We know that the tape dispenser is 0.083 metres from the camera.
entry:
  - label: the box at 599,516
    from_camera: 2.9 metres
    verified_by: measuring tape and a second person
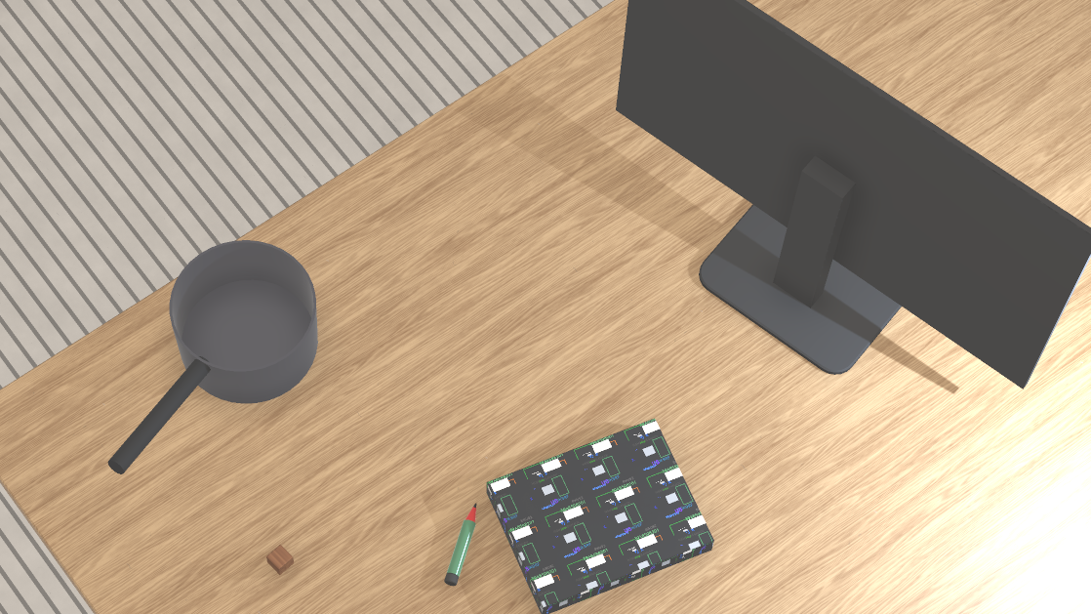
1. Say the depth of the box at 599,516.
2.9 metres
